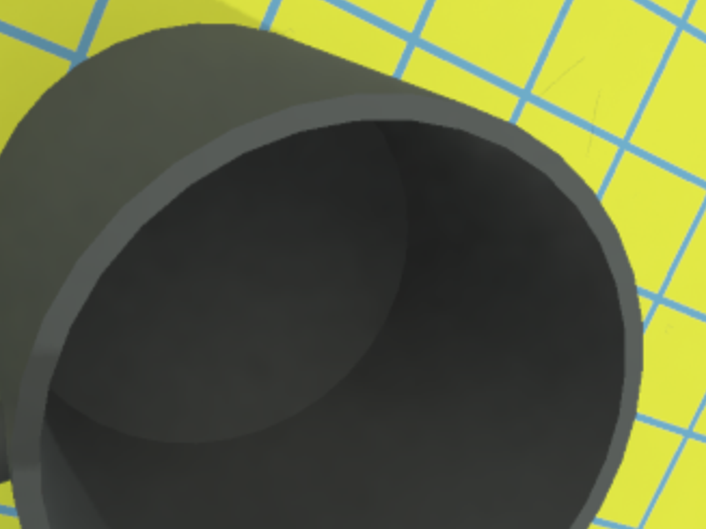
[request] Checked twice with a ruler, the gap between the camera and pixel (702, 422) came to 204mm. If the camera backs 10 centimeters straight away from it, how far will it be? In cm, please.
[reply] That would be 30.4 centimeters.
